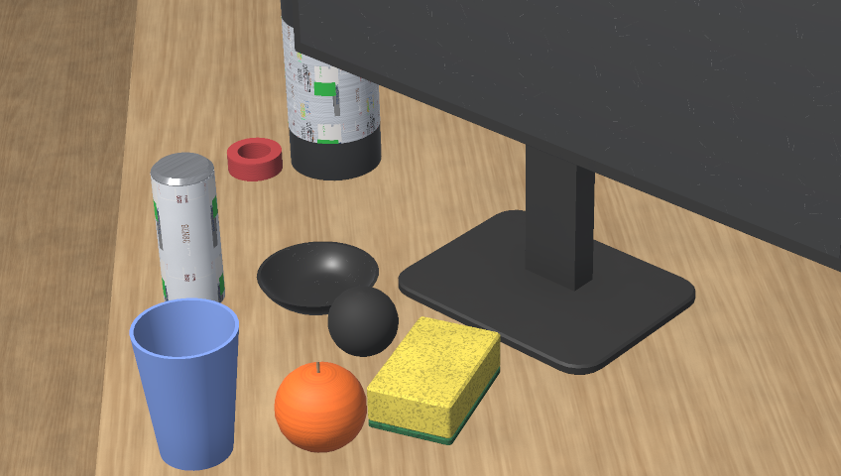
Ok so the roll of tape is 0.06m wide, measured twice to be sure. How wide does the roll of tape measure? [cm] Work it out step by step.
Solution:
True size = 6.0 cm (as stated)
There's nothing to calculate: the width is 6.0 cm.
